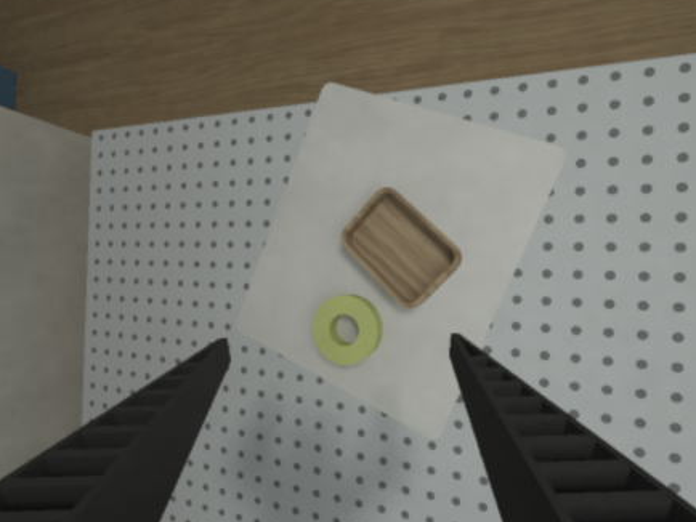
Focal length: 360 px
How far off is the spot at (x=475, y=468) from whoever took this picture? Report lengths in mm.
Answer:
326 millimeters.
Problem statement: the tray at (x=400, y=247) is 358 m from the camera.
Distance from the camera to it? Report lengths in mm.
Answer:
Roughly 358 millimeters. The 358 m figure must have the wrong number or unit.
